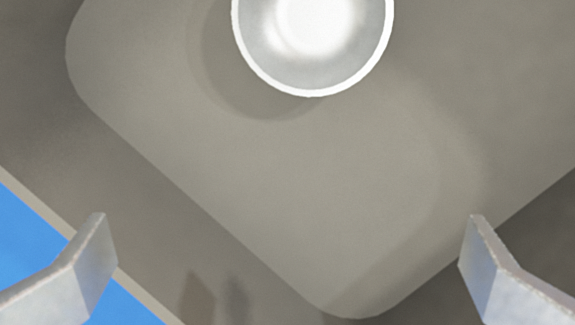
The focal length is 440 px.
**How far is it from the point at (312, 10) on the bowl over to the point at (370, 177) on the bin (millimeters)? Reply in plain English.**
As the crow flies, the point at (312, 10) on the bowl to the point at (370, 177) on the bin is 100 millimeters.

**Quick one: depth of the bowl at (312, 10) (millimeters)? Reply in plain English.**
The camera depth at the bowl at (312, 10) is 234 millimeters.

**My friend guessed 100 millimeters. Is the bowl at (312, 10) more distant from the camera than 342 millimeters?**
nope

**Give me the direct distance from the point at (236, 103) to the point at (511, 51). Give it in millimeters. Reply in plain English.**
A straight line from the point at (236, 103) to the point at (511, 51) would be 151 millimeters long.

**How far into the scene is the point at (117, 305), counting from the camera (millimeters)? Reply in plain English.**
The z-distance from the camera to the point at (117, 305) is 339 millimeters.

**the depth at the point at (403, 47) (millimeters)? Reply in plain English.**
The depth of the point at (403, 47) is 234 millimeters.

